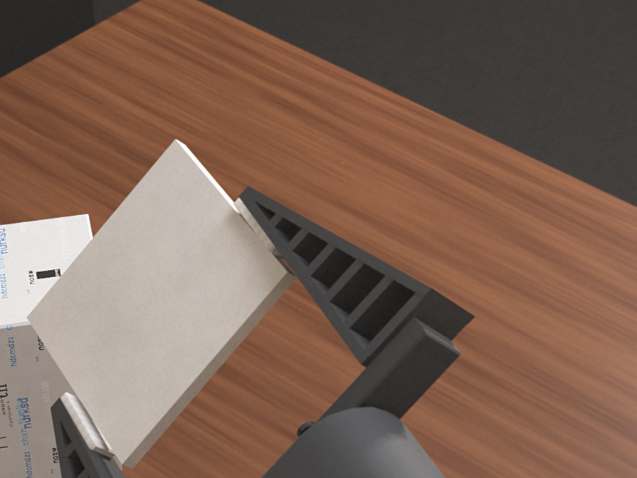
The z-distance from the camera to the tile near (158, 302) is 462 millimeters.
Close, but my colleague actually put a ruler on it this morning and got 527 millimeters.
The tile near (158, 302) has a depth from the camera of 527 millimeters.
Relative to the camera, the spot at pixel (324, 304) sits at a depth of 479 millimeters.
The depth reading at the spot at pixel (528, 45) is 3003 millimeters.
